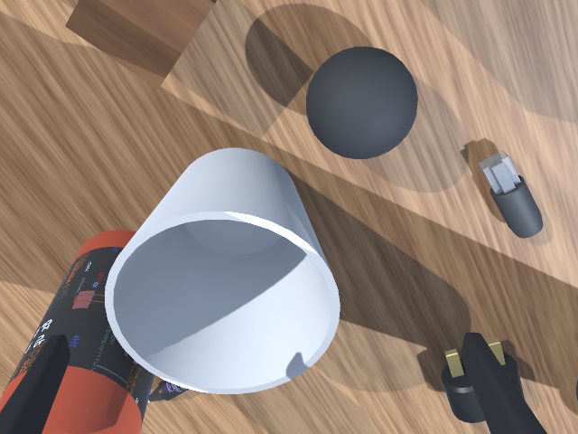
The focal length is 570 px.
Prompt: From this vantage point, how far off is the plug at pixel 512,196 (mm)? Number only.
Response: 251

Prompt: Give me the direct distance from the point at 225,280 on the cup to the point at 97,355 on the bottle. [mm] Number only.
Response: 74

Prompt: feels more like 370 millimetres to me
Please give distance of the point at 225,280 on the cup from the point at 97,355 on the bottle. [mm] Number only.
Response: 74

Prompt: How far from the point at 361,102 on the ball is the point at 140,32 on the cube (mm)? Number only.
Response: 80

